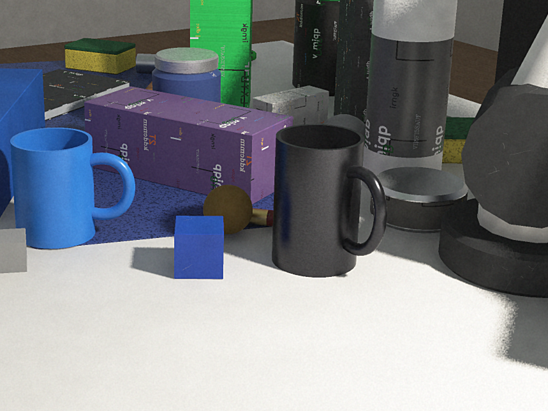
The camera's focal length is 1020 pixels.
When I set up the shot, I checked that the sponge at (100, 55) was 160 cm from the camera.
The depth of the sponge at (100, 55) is 160 cm.
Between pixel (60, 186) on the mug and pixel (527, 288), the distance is 42.8 cm.
